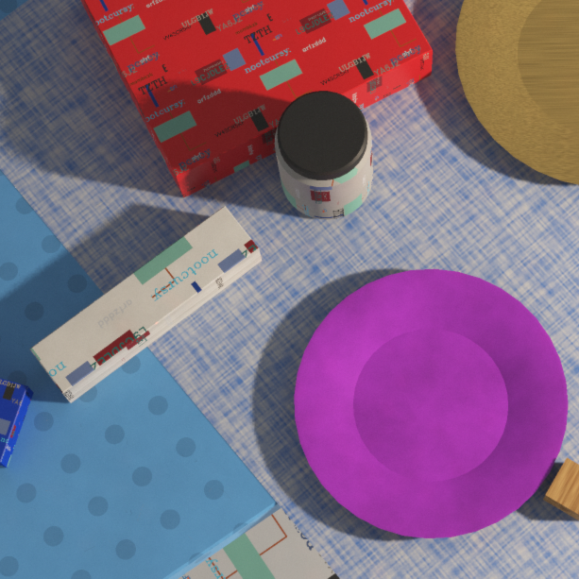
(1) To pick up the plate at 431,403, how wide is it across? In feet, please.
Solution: 0.7 feet
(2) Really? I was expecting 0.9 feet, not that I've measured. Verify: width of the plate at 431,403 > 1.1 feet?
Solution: no
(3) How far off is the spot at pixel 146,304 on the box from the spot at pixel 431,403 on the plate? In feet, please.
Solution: 0.8 feet
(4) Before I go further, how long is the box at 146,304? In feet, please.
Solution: 0.6 feet
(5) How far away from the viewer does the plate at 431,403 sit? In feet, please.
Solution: 4.5 feet
